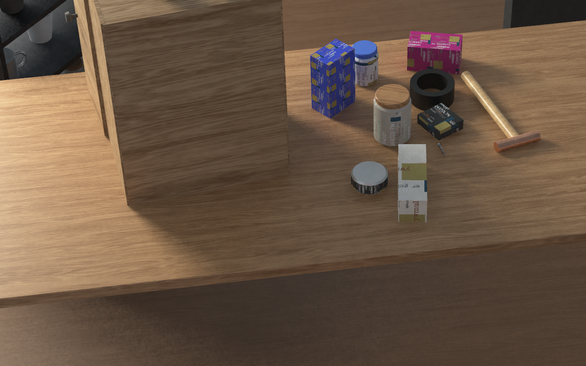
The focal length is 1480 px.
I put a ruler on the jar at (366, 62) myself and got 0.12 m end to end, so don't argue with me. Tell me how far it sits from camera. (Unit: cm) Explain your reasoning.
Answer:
Real size ≈ 12.0 cm (as stated)
Edge pixels: (364, 40), (368, 85)
Size in pixels = √((368 - 364)² + (85 - 40)²) = 45 px
Depth = focal length · real size / size in pixels = 1480 · 12.0 / 45 = 394.7 cm
